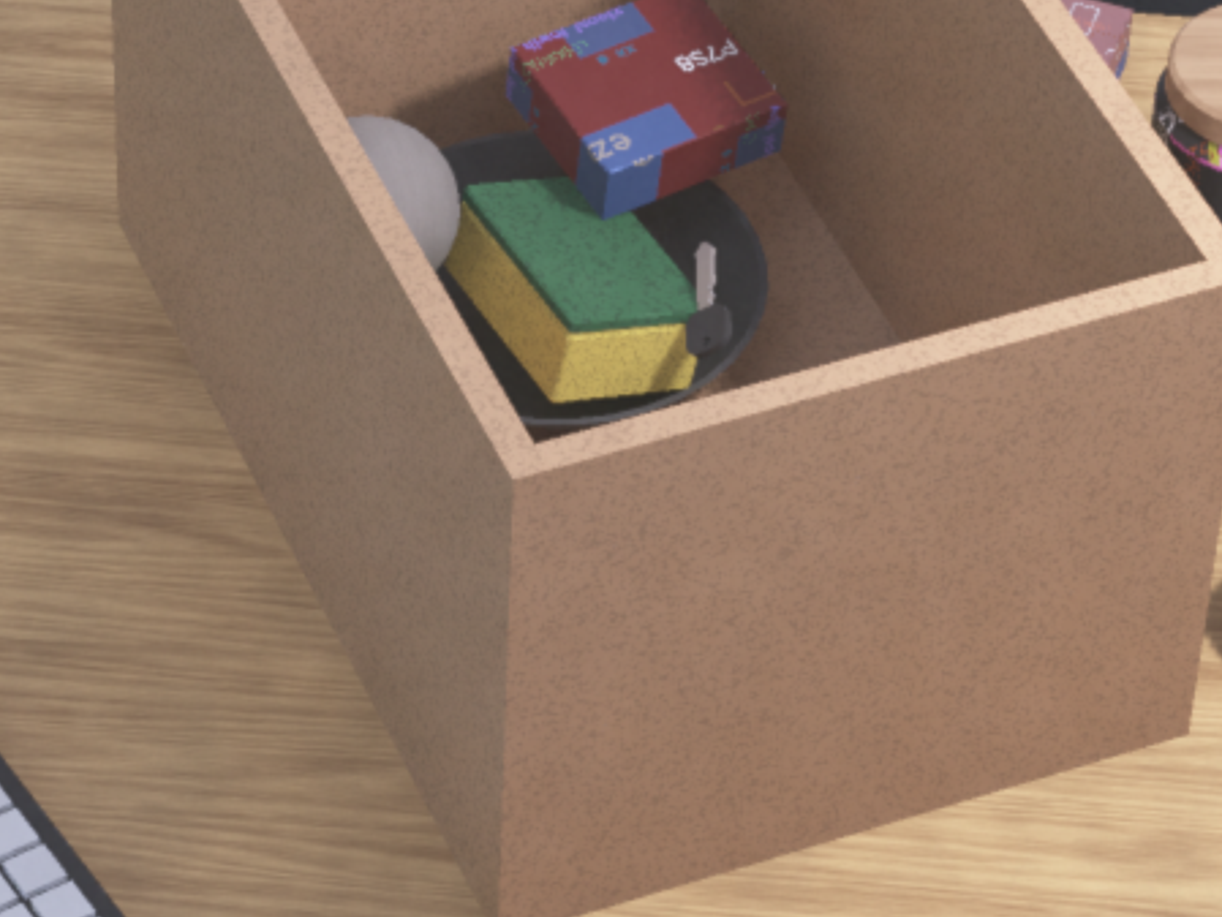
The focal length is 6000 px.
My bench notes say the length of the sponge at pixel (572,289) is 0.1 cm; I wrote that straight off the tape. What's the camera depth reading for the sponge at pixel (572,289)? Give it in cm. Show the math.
0.1 cm can't be right, so I'll go by the picture.
Real span ~ 10.0 cm
Opposite edges: (496, 183), (659, 391)
Span in the image = sqrt((659 - 496)**2 + (391 - 183)**2) = 264 px
Depth = focal length * real span / span in the image = 6000 * 10.0 / 264 = 227.3 cm
